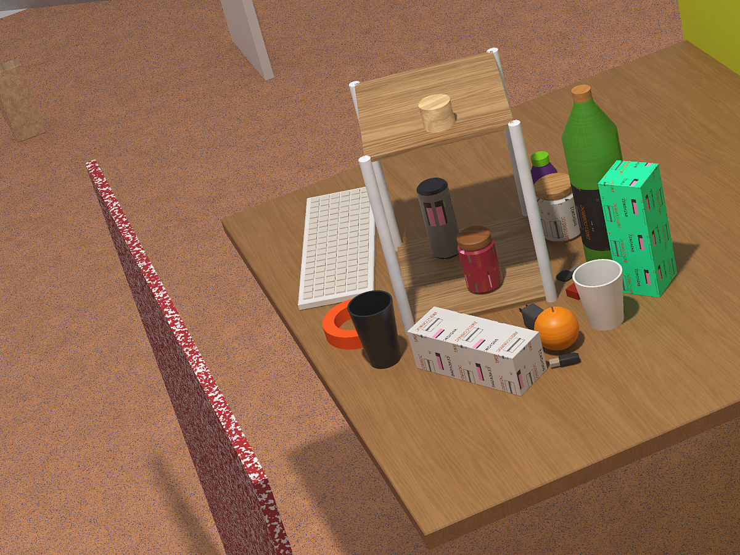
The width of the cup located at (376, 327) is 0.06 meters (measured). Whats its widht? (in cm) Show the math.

True size = 6.0 cm, as given
So the width is 6.0 cm.
